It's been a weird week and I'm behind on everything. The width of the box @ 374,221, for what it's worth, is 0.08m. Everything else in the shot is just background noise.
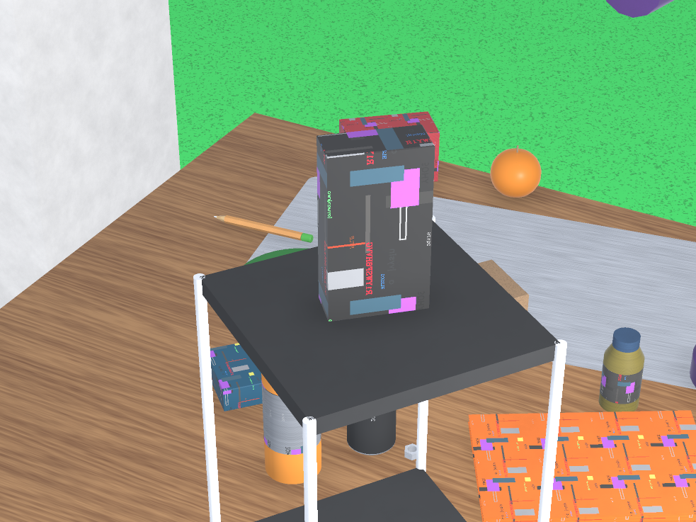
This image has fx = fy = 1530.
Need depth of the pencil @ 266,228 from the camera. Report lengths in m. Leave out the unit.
1.71
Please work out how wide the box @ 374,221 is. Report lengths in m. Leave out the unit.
0.08
